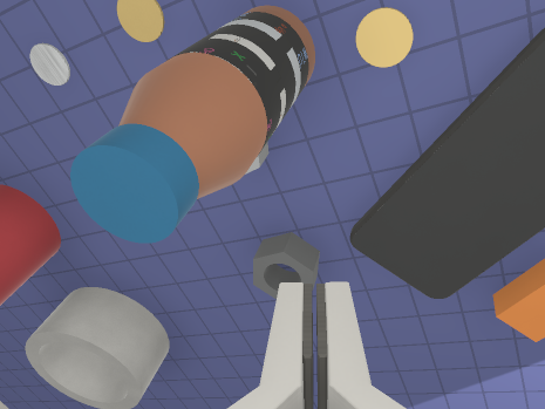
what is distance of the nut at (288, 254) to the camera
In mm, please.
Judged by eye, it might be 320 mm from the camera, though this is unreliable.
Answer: Depth: 268 mm.
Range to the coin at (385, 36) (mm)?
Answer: 202 mm from the camera.
